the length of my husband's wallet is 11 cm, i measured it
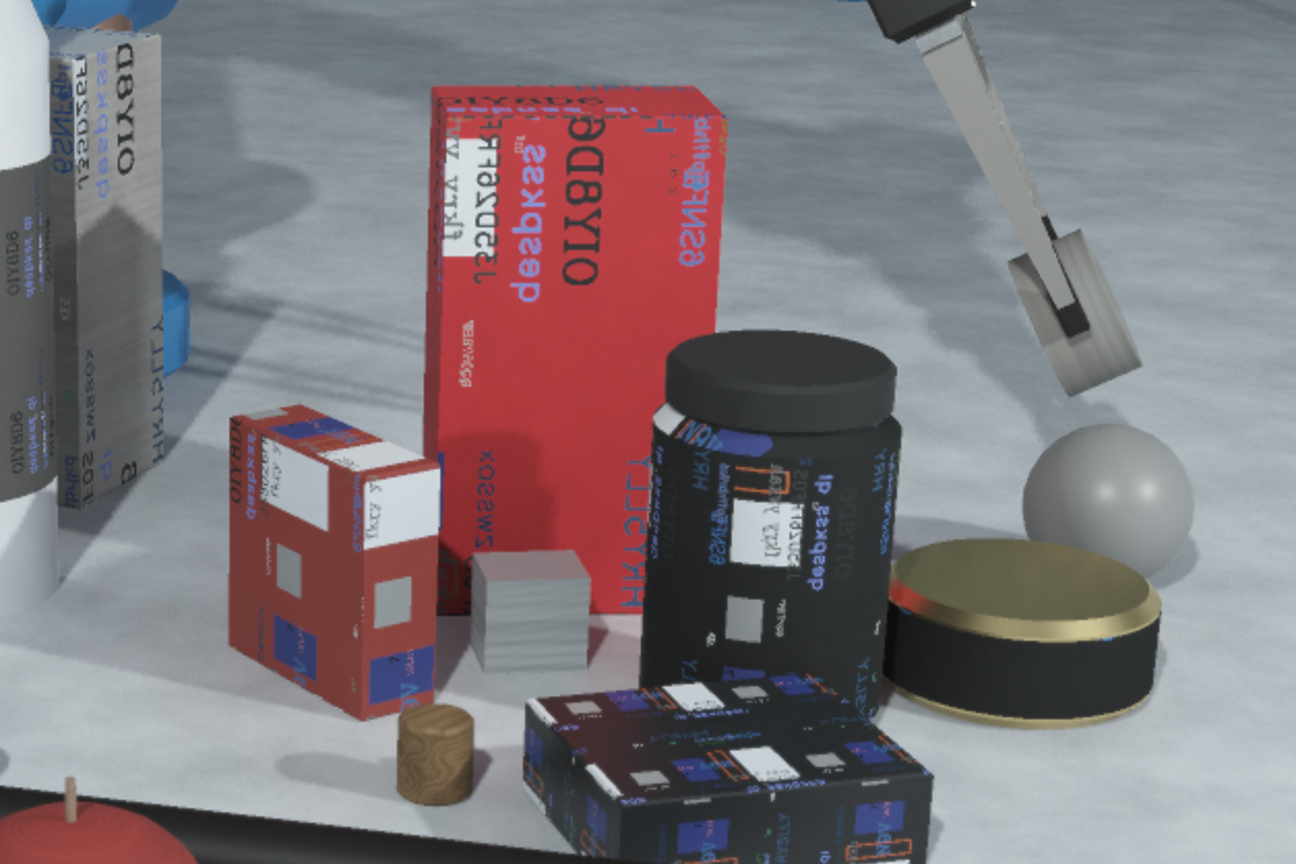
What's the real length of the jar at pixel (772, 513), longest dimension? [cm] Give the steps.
Distance ≈ 83.3 cm
Opposite edges: (756, 677), (785, 331)
Span in pixels = sqrt((785 - 756)^2 + (677 - 331)^2) = 347 px
Focal length ≈ 2830 px
Actual span = distance * span in pixels / focal length = 83.3 * 347 / 2830 = 10.2 cm
